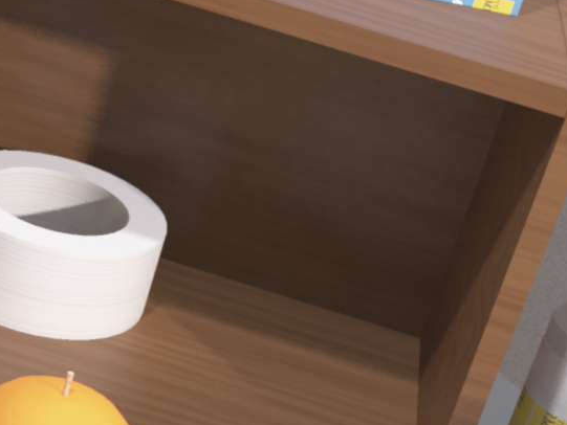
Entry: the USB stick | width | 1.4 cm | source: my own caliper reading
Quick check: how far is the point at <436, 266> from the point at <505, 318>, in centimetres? Just about 20.2 cm.
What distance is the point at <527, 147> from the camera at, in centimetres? It's about 84.3 cm away.
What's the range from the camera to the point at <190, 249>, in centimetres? Close to 101 cm.
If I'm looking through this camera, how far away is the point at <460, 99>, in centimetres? I'd say 96.5 cm.
